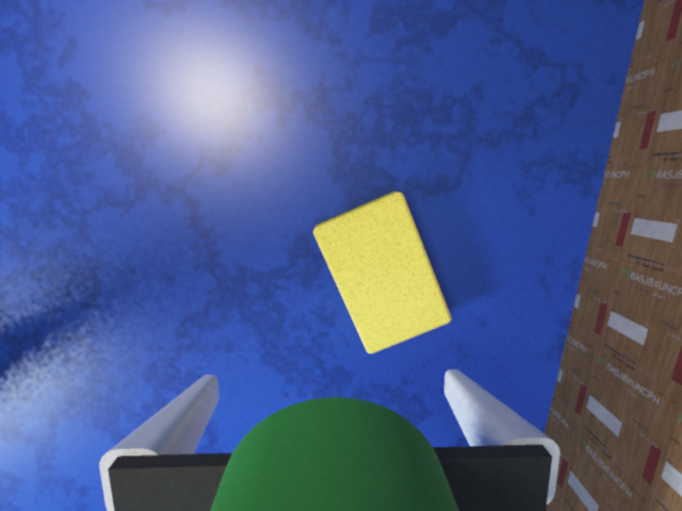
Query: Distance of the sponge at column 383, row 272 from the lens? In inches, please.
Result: 10 in
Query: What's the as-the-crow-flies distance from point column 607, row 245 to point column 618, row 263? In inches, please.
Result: 1.9 in
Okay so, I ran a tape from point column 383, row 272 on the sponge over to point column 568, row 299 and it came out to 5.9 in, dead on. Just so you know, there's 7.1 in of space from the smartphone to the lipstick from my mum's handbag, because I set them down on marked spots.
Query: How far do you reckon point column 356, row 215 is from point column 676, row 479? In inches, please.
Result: 27.2 in
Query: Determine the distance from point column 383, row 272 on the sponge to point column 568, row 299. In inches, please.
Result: 5.9 in
